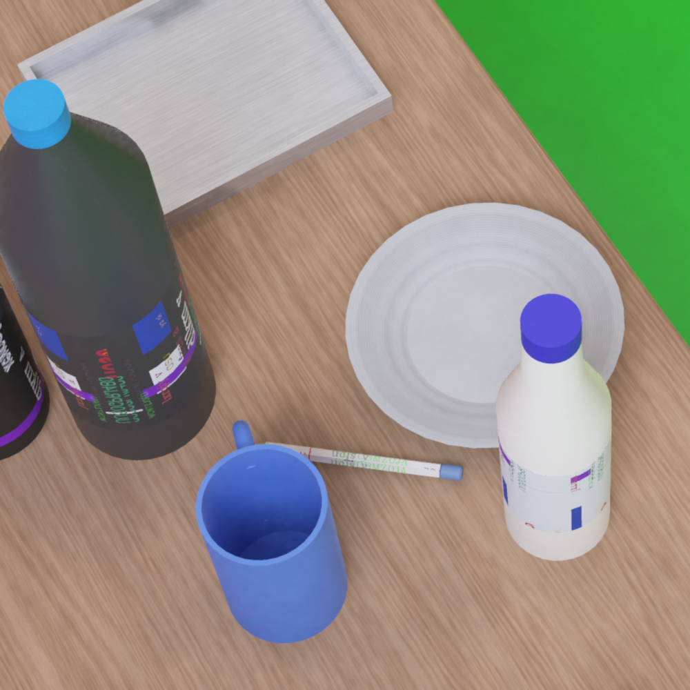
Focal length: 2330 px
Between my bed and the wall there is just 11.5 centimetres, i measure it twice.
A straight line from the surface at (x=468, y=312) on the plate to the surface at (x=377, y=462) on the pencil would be 11.3 centimetres long.
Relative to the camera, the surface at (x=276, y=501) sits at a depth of 130.4 centimetres.
